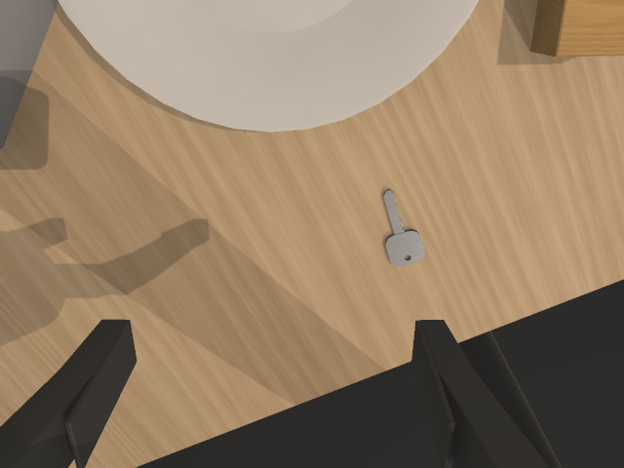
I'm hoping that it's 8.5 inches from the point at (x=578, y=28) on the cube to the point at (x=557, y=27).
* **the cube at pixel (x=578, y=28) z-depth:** 9.3 inches.
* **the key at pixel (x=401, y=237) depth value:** 12.4 inches.
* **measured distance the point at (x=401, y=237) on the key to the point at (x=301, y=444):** 24.7 inches.
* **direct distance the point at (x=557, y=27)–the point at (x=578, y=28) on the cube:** 0.4 inches.
